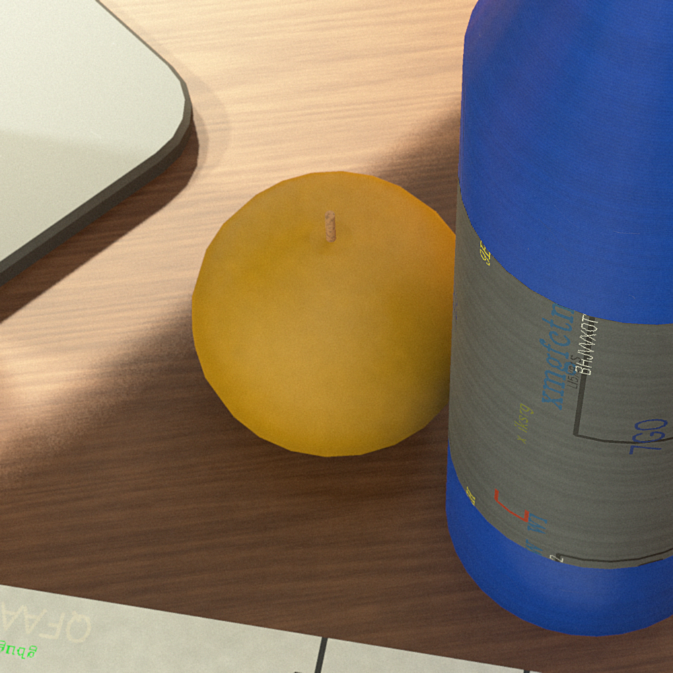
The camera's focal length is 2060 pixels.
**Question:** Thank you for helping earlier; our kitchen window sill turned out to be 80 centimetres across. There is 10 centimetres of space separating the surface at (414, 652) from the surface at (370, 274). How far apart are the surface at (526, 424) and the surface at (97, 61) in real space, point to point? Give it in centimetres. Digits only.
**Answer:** 23.3

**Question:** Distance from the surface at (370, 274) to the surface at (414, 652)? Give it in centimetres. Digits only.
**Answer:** 10

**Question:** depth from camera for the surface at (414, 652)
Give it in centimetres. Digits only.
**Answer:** 53.4

